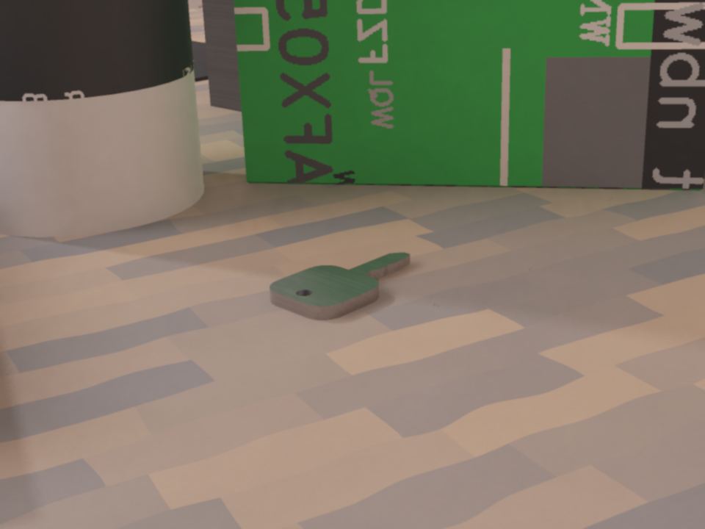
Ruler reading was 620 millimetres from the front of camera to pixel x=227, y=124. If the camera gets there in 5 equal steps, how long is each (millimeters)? 124mm
